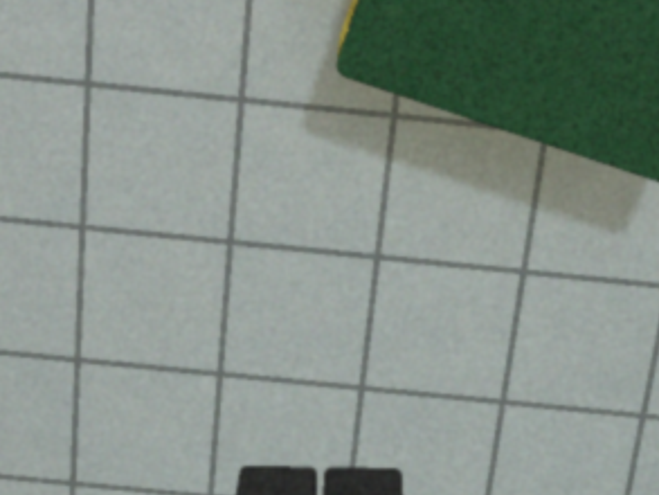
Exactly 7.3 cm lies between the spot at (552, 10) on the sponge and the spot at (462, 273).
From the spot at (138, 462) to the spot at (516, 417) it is 9.2 cm.
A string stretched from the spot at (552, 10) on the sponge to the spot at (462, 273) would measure 7.3 cm.
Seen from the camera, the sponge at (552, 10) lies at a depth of 24.8 cm.
